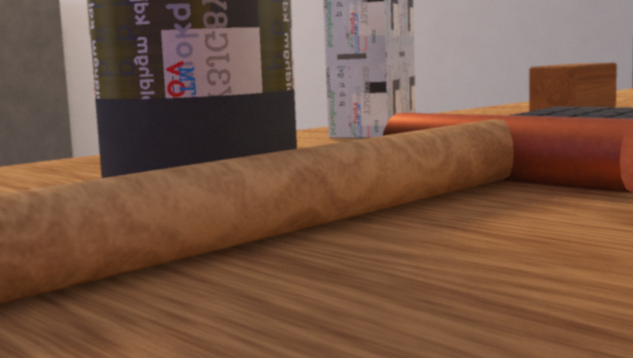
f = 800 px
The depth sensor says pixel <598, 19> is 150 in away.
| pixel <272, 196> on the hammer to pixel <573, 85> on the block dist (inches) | 17 |
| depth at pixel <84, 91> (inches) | 132 |
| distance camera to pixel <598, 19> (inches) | 150 |
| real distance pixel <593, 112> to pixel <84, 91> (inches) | 124 |
